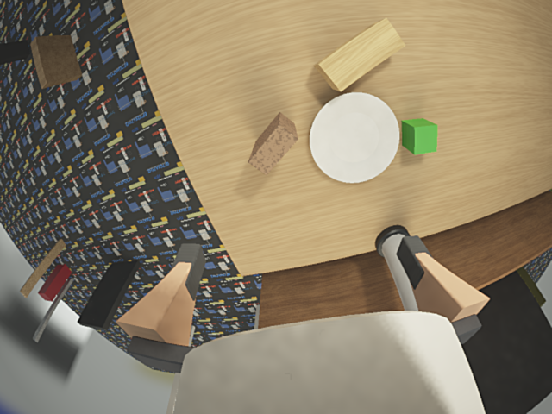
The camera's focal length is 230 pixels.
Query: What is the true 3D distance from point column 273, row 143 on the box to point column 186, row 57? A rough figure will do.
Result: approx 22 cm
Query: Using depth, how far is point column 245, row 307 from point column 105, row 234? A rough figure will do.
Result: Somewhere around 145 cm.
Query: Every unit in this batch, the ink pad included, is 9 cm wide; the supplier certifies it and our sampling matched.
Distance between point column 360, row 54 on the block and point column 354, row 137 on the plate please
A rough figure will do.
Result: About 15 cm.
